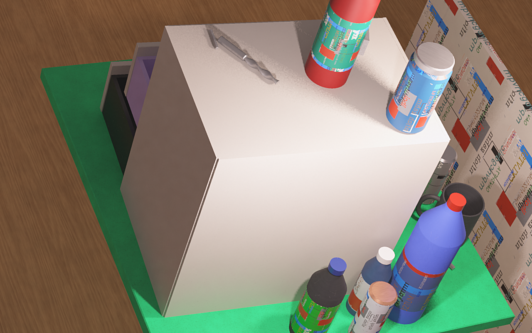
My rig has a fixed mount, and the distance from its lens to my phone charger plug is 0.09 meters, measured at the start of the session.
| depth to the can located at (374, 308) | 2.45 meters |
